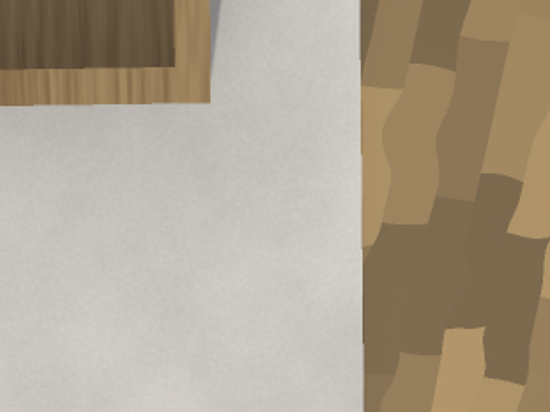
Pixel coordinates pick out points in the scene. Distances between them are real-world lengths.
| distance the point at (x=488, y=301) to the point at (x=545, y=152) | 3 cm |
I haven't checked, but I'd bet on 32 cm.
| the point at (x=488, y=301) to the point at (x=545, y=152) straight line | 3 cm |
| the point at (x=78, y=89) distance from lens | 15 cm |
